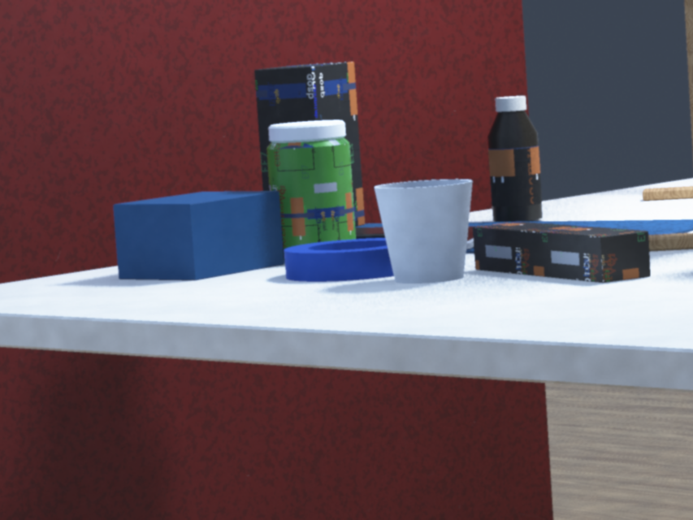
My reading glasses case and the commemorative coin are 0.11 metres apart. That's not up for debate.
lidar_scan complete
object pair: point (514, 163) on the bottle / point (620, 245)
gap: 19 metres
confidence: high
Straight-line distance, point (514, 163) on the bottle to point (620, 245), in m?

About 0.58 metres, going by the photo. Is 19 metres a typo?

